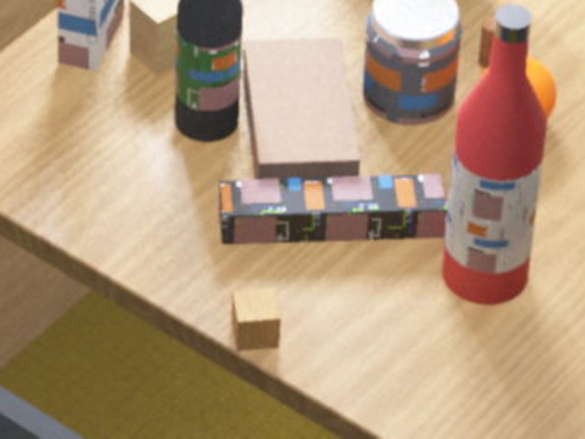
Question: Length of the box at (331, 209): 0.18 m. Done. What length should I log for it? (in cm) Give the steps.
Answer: Real size = 18.0 cm (from the question)
Answer: 18.0 cm
